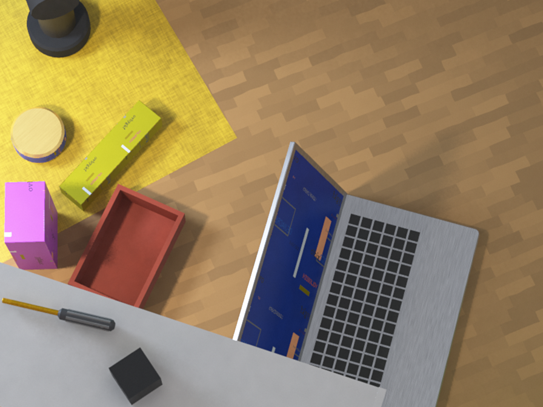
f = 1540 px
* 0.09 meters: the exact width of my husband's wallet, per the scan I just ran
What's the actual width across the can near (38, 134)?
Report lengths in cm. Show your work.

Distance from the camera ≈ 241.7 cm
Endpoints: (14, 147), (62, 123)
Apparent size = sqrt((62 - 14)^2 + (147 - 123)^2) = 54 px
Physical size = distance from the camera * apparent size / focal length = 241.7 * 54 / 1540 = 8.5 cm
